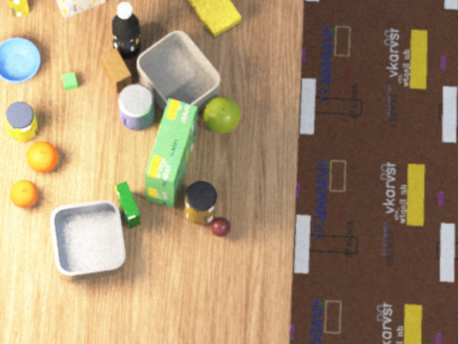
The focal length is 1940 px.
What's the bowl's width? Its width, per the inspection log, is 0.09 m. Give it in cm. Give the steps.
Actual size = 9.0 cm (from the question)
There's nothing to calculate: the width is 9.0 cm.
